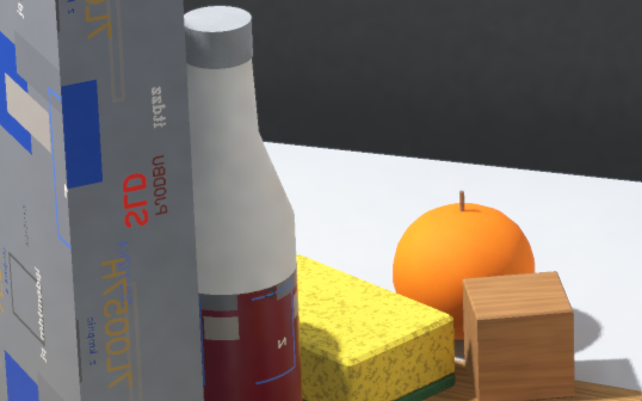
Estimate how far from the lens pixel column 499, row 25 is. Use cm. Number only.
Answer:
247
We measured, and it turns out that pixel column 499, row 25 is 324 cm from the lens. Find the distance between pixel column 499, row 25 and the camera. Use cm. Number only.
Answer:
324
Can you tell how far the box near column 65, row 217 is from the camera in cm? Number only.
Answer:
247
